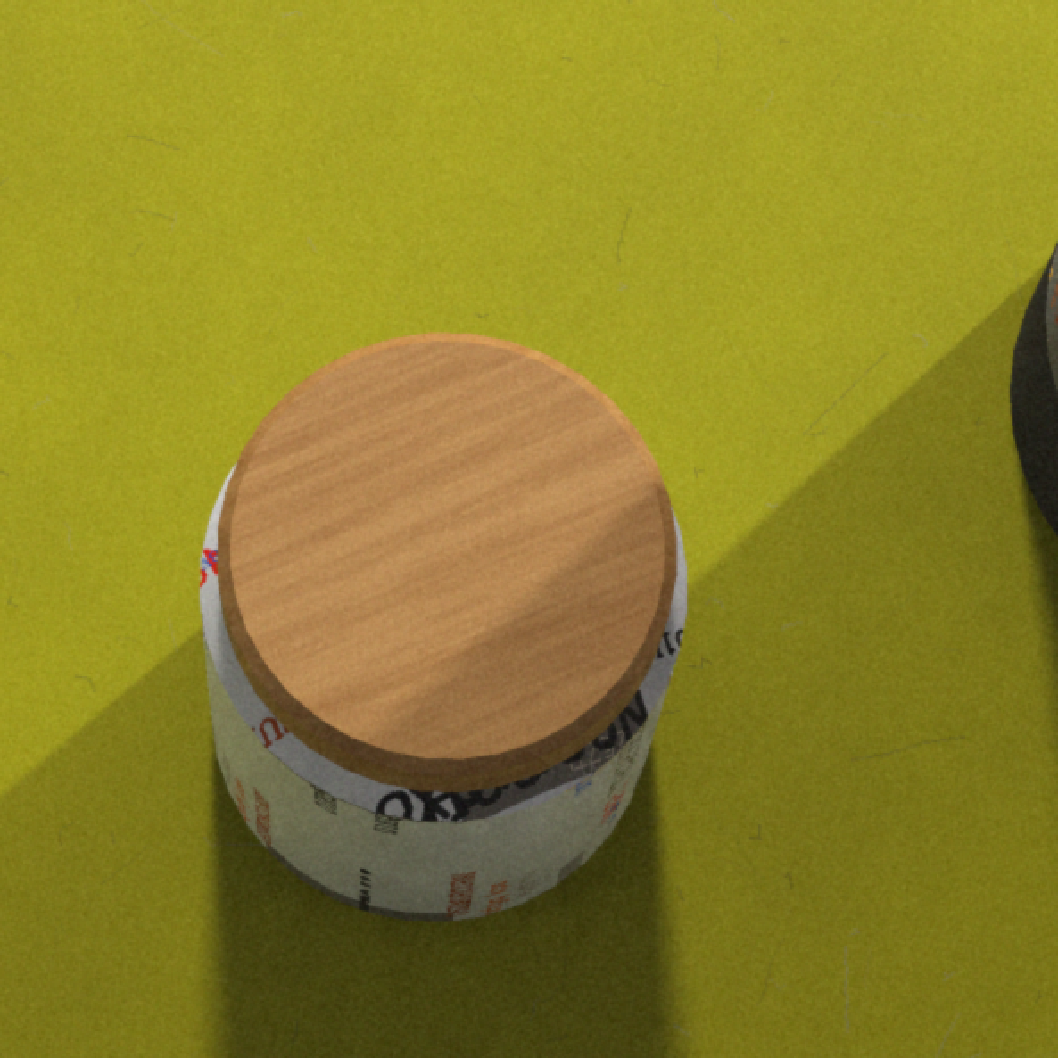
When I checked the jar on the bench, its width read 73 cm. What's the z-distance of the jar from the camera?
roughly 656 mm

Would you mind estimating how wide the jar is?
That 73 cm doesn't fit this picture. I'd estimate 73 mm.

